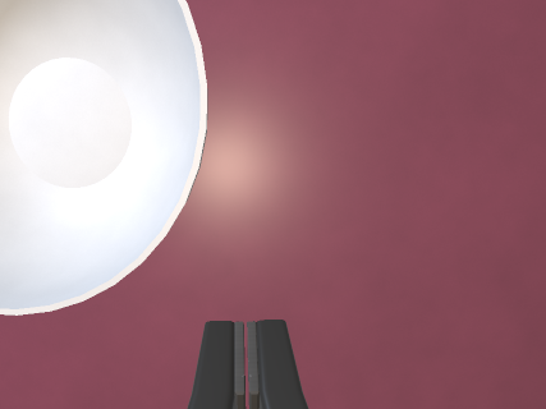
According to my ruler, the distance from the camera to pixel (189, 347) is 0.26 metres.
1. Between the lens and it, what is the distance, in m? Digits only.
0.26
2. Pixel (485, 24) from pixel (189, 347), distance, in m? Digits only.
0.26
